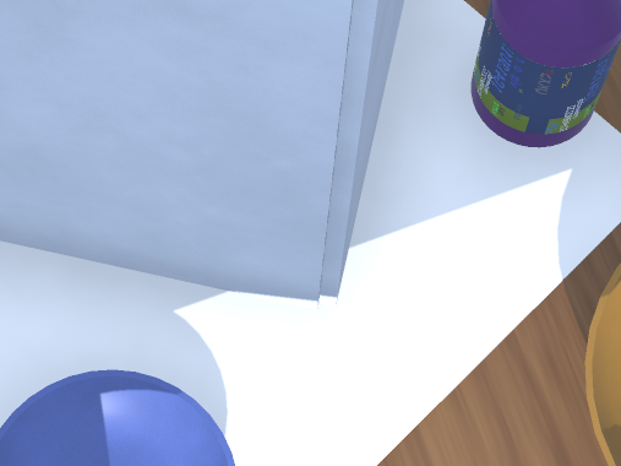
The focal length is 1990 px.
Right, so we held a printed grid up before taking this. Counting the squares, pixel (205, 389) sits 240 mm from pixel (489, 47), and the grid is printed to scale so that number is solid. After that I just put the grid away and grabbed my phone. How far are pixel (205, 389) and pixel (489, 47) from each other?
The stated value is 240 mm.

